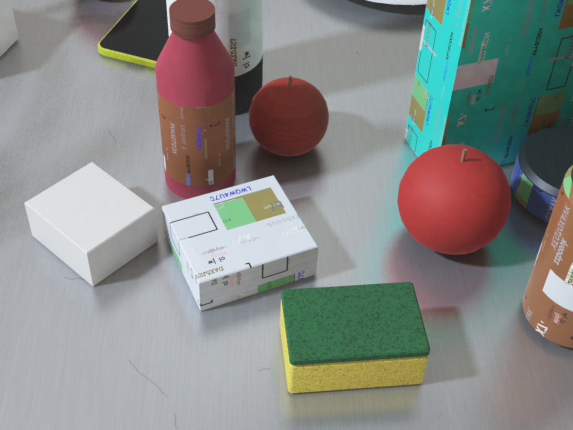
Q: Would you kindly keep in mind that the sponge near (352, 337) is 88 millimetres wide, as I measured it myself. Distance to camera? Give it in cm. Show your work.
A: Real size: about 8.8 cm (your figure)
Endpoints: (282, 341), (424, 331)
Size in the image = sqrt((424 - 282)^2 + (341 - 331)^2) = 142 px
Focal length: about 900 px
Distance from the camera = focal length * real size / size in the image = 900 * 8.8 / 142 = 55.8 cm
